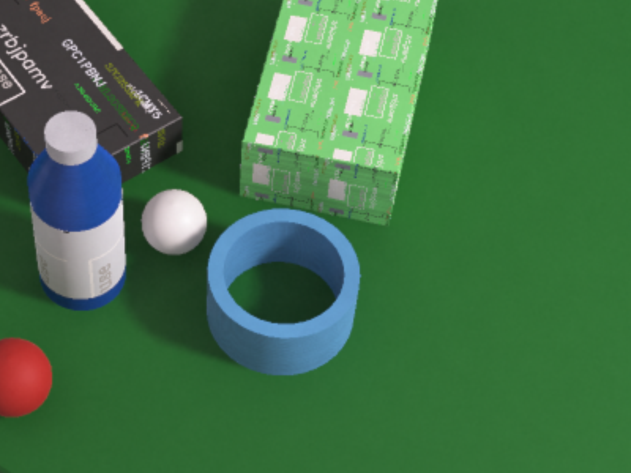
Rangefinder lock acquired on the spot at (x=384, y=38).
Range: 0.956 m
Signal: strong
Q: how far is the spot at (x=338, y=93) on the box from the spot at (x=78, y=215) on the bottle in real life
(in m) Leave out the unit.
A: 0.174
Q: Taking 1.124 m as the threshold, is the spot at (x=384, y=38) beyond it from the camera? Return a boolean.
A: False
